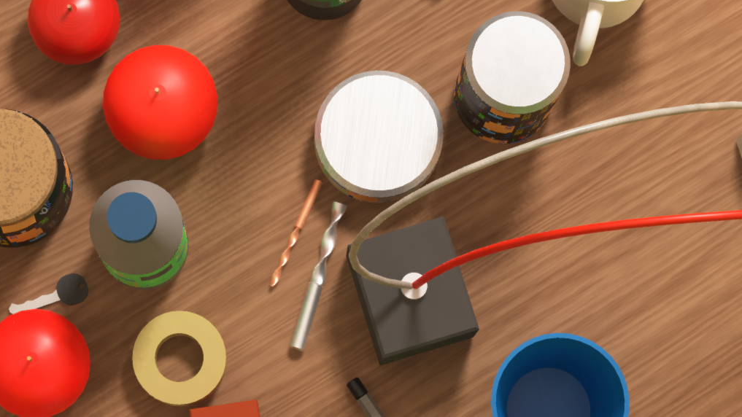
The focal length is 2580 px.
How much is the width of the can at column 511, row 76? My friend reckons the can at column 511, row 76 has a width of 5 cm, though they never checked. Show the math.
Distance ≈ 161.7 cm
Edges: (462, 61), (560, 94)
Span in the image = √((560 − 462)² + (94 − 61)²) = 103 px
Real span = distance × span in the image ÷ focal length = 161.7 × 103 ÷ 2580 = 6.5 cm
